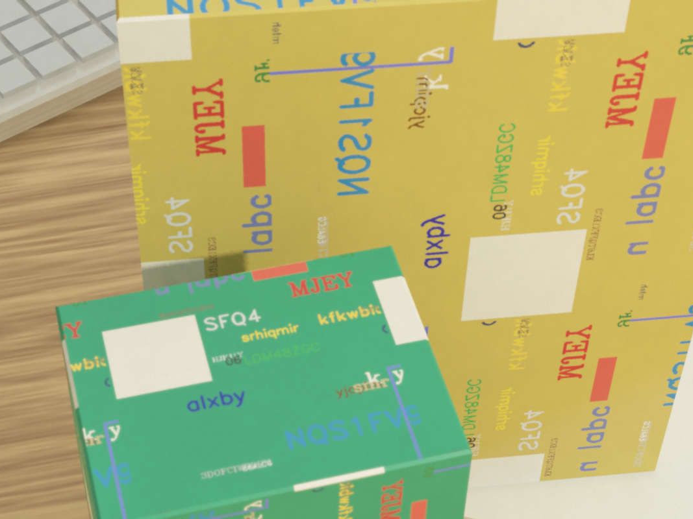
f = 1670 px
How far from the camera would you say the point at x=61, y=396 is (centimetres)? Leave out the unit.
60
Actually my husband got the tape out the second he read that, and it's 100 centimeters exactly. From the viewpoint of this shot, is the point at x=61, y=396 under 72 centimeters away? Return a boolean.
false
